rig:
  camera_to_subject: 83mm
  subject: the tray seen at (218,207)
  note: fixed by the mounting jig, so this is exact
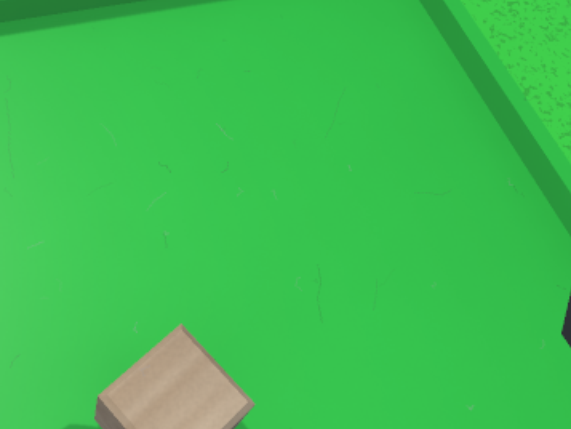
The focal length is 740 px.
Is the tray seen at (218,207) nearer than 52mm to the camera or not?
No
